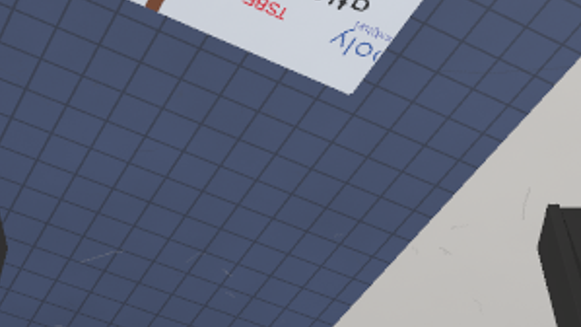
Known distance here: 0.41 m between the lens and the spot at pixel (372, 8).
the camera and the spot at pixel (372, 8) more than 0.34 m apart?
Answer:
yes
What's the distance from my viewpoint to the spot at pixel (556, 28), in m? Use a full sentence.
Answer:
Seen from the camera, the spot at pixel (556, 28) lies at a depth of 0.44 m.
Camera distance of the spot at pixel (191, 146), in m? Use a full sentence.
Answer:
The spot at pixel (191, 146) has a depth from the camera of 0.49 m.
